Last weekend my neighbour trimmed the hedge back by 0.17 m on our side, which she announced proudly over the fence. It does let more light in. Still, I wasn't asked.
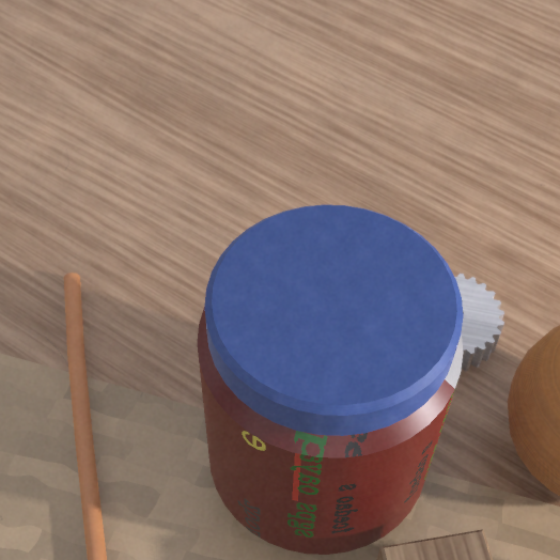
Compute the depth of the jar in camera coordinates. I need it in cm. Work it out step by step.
Real span ~ 7.2 cm
Edges: (201, 379), (457, 379)
Span in pixels = 457 - 201 = 256 px
Focal length ~ 960 px
Depth = focal length * real span / span in pixels = 960 * 7.2 / 256 = 27.0 cm
